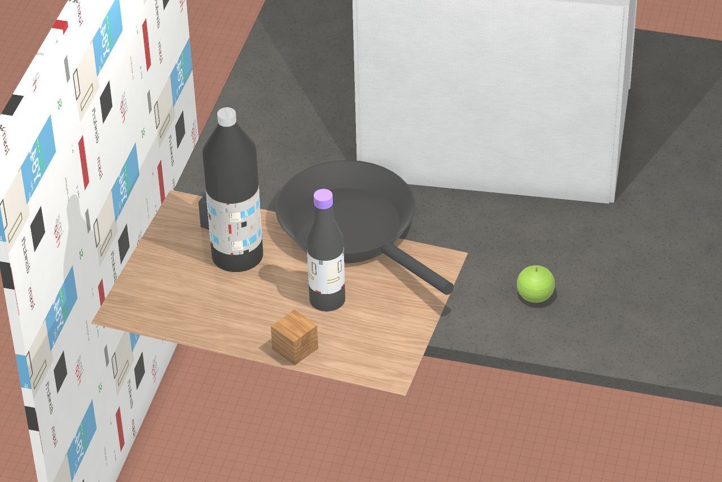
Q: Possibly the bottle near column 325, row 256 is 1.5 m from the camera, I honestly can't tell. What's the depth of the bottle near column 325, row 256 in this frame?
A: 3.63 m.
